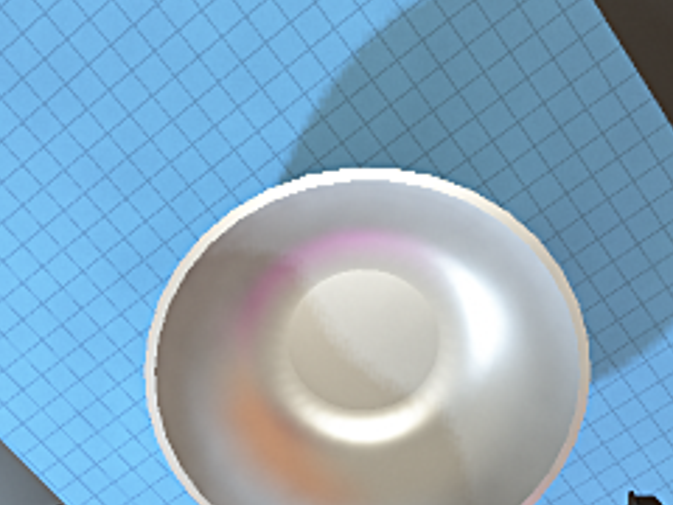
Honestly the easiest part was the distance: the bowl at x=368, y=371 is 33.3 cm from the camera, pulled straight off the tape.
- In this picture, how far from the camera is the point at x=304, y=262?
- 32 cm.
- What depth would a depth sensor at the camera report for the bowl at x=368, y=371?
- 33.3 cm.
